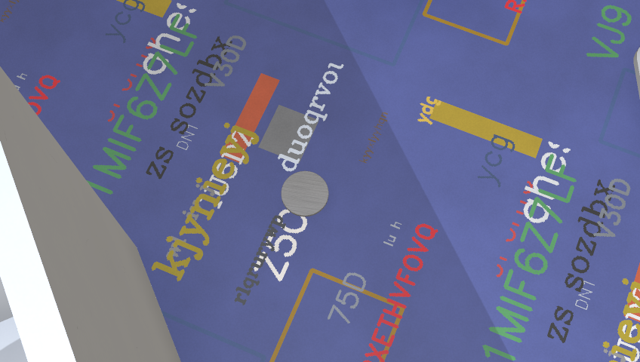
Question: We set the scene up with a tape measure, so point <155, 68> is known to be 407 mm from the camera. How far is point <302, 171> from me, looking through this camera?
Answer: Point <302, 171> has a depth from the camera of 386 mm.

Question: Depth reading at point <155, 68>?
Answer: The camera sees point <155, 68> at a depth of 407 mm.

